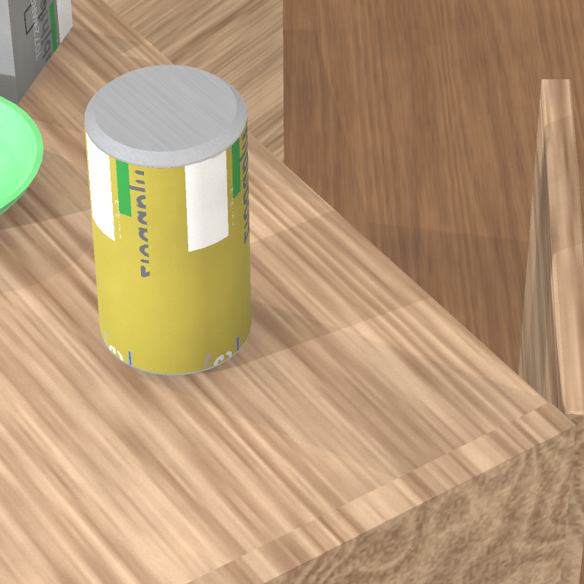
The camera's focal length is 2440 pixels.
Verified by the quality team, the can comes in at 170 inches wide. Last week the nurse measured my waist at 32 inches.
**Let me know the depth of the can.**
38.7 inches

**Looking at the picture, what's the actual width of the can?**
170 inches can't be right. It looks like about 2.6 inches.

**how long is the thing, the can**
5.2 inches

